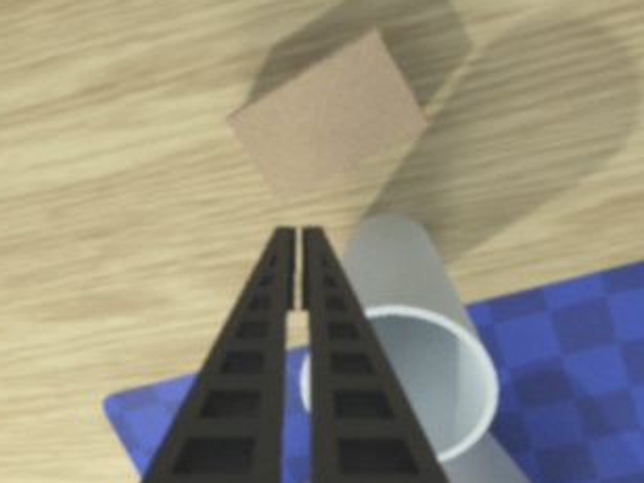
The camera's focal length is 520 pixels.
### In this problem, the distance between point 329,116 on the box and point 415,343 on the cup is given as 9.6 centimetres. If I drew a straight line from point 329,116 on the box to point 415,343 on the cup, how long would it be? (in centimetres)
9.6 centimetres

